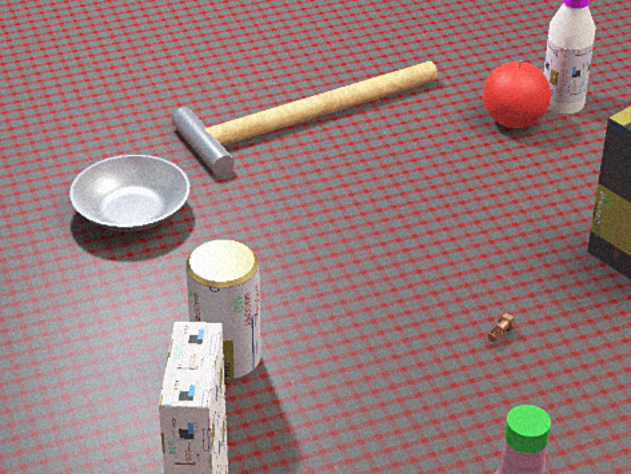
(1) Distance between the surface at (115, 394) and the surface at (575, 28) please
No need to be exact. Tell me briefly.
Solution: roughly 69 centimetres
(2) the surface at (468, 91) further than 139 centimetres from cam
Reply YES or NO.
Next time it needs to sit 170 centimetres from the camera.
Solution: YES
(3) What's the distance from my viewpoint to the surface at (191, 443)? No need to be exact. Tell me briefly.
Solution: The camera is 111 centimetres from the surface at (191, 443).
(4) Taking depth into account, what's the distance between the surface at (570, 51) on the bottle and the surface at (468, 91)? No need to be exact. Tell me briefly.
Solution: I get 14 centimetres.
